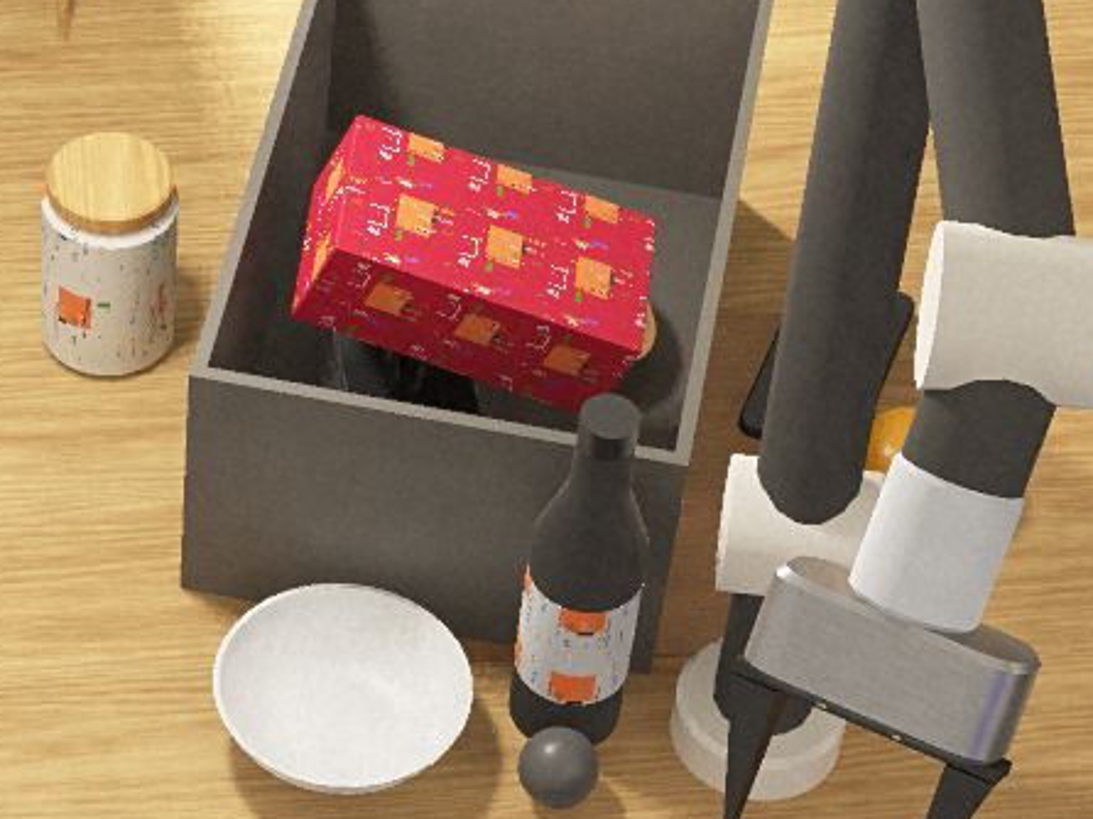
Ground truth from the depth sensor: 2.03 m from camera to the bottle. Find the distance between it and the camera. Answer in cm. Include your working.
Distance from the camera ≈ 203.0 cm (as stated)
There's nothing to calculate: the depth is 203.0 cm.
